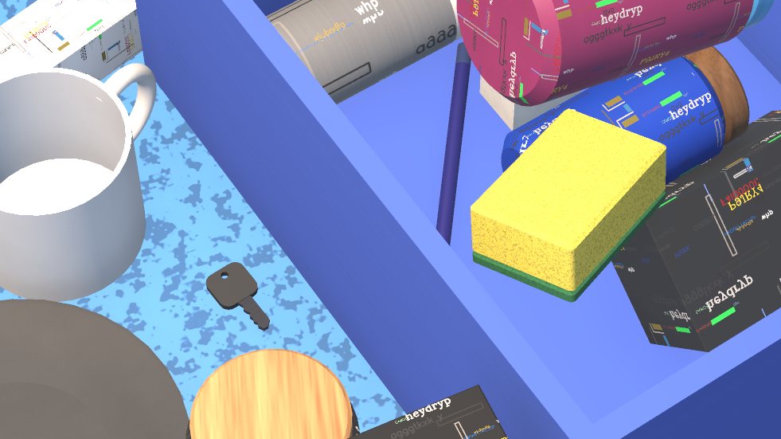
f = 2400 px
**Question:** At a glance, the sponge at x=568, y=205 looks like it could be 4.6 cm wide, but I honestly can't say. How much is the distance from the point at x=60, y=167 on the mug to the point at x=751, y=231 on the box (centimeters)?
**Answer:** 37.7 centimeters

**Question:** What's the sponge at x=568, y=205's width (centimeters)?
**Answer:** 6.4 centimeters

